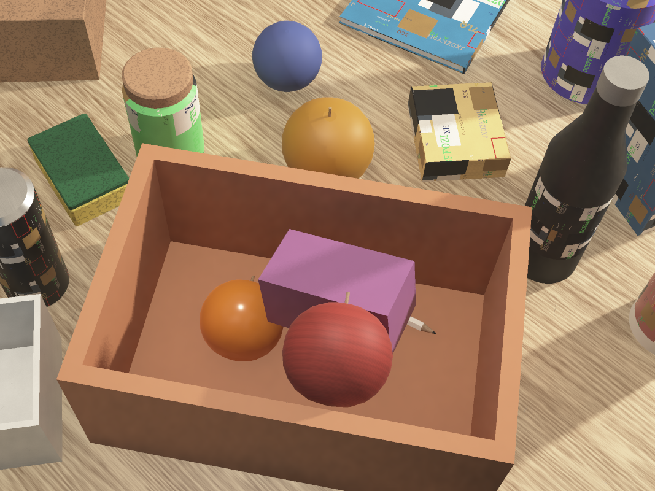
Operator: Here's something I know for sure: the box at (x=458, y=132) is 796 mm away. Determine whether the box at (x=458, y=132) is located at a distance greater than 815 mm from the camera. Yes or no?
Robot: No.
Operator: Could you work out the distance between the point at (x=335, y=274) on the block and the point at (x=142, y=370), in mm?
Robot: 179
